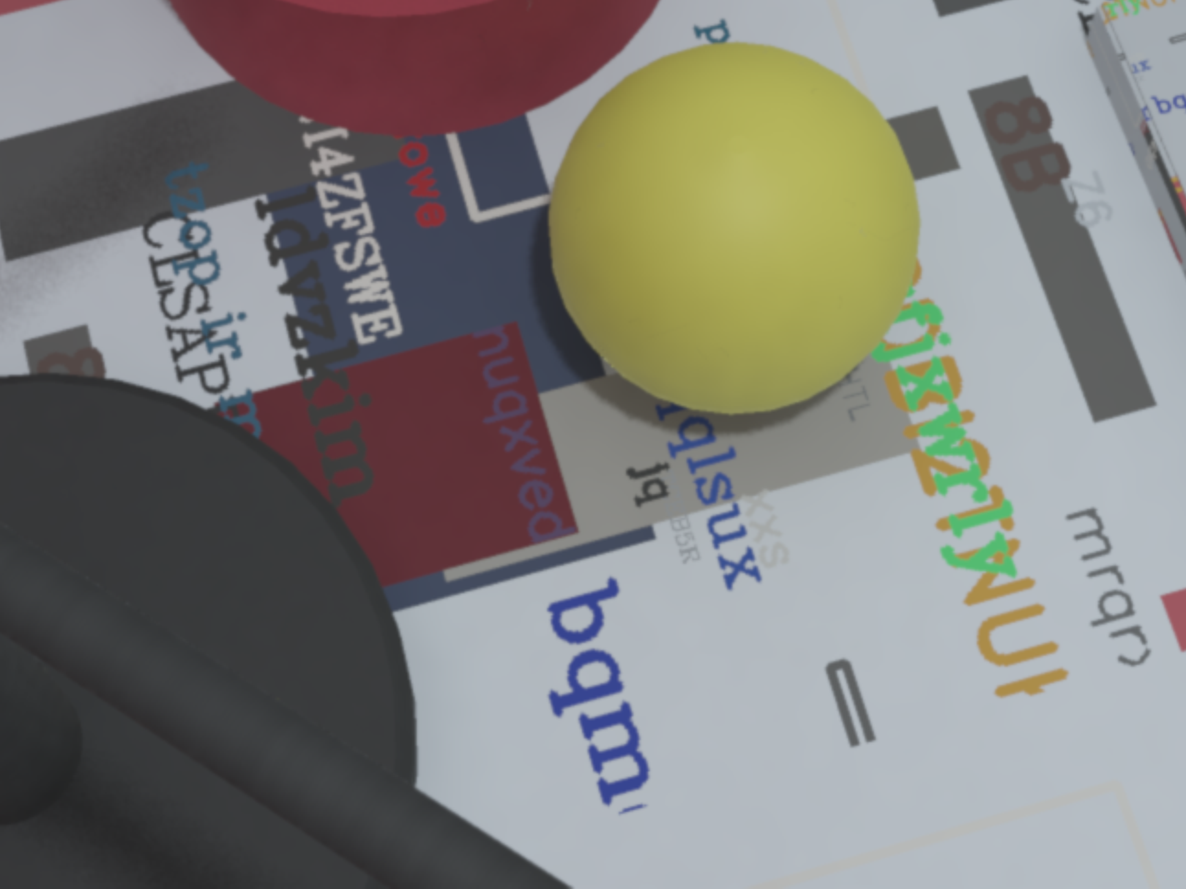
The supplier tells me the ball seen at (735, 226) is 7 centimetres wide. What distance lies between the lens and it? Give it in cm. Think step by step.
True size = 7.0 cm (given)
Opposite edges: (549, 227), (918, 227)
Size in the image = 918 - 549 = 369 px
Focal length: about 2710 px
Depth = focal length * true size / size in the image = 2710 * 7.0 / 369 = 51.4 cm
